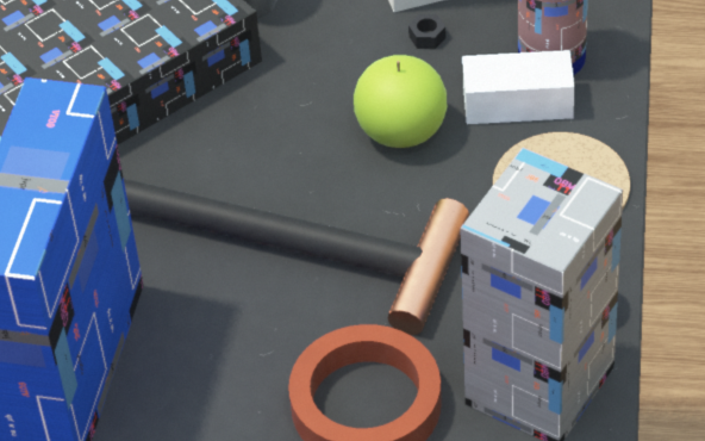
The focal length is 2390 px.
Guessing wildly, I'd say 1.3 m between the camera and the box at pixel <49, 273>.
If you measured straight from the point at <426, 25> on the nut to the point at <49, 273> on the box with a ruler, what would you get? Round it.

0.5 m

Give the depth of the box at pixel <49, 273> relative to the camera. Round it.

1.5 m

